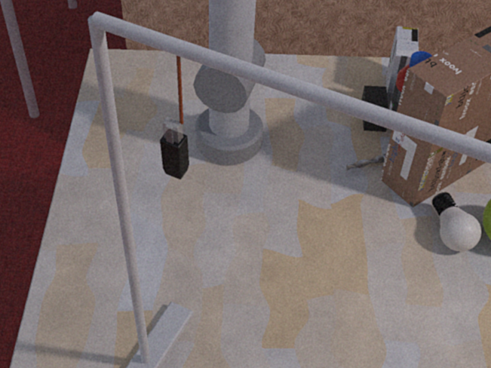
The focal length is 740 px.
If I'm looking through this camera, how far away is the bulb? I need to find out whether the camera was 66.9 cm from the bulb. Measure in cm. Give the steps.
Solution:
Physical size ~ 4.0 cm
Edges: (440, 234), (464, 211)
Apparent size = sqrt((464 - 440)**2 + (234 - 211)**2) = 33 px
Distance from the camera = focal length * physical size / apparent size = 740 * 4.0 / 33 = 89.7 cm
